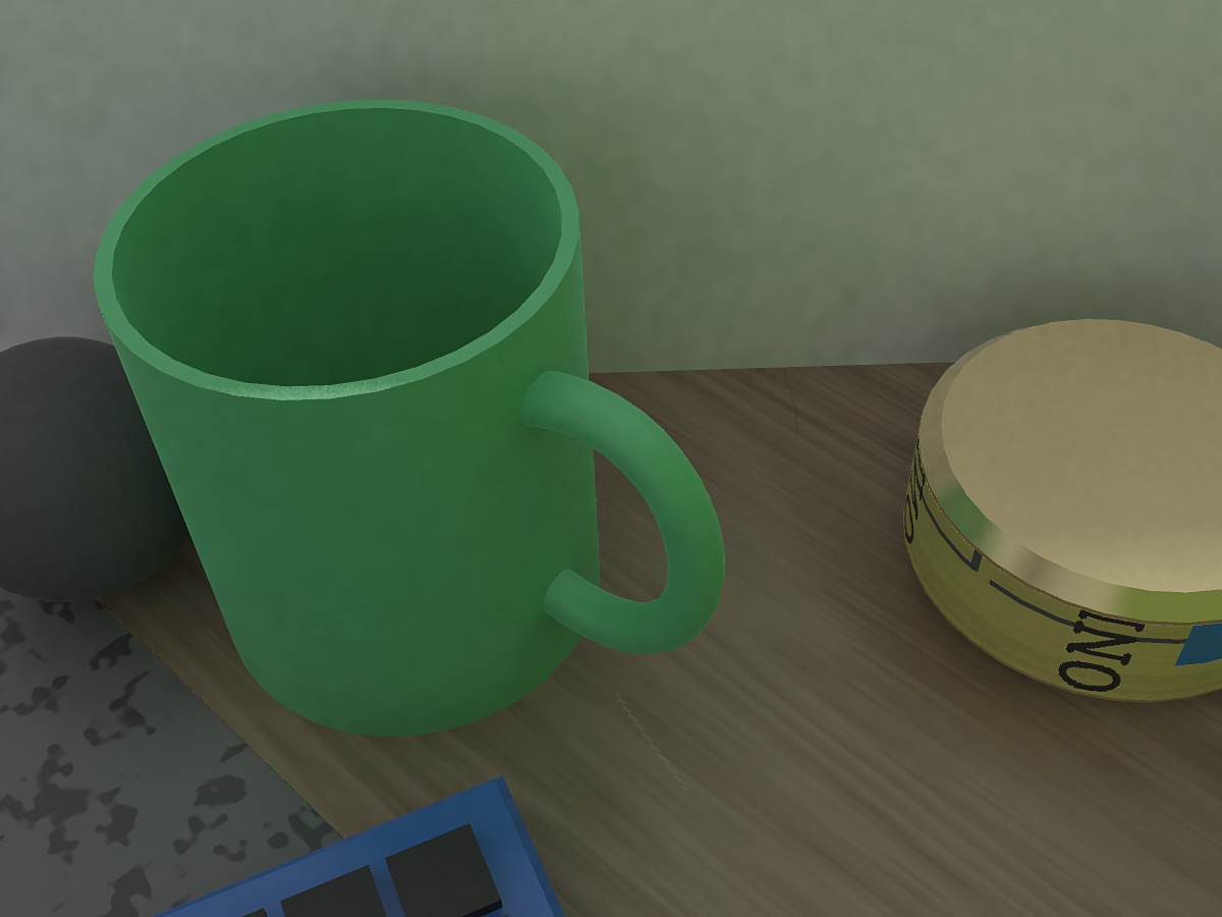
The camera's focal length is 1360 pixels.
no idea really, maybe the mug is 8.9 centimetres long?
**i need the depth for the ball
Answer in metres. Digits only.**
0.266

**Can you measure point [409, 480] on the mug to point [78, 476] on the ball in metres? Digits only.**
0.083

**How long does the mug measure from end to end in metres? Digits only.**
0.125

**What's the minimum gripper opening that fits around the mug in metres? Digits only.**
0.08

